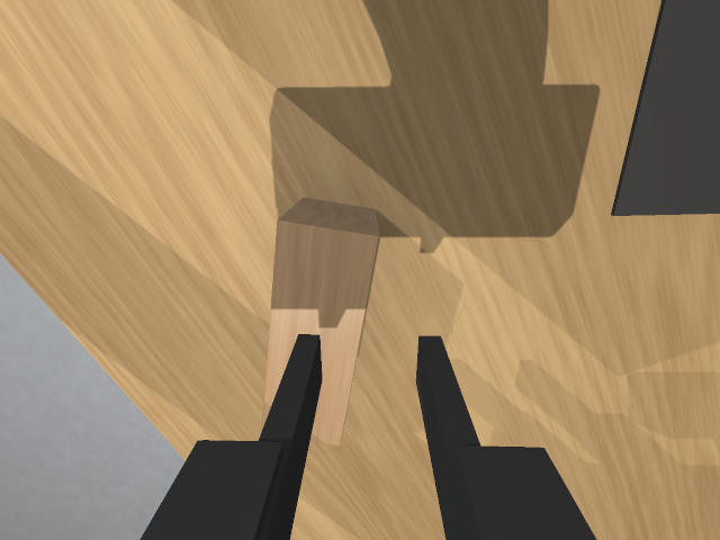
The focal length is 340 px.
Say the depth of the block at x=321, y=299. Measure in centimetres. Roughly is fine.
It's roughly 13cm from the lens.

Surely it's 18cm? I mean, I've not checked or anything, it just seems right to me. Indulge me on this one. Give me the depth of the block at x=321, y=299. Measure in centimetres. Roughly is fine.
The block at x=321, y=299 sits about 13cm away.

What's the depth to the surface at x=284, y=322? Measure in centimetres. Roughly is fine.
It's roughly 14cm from the lens.

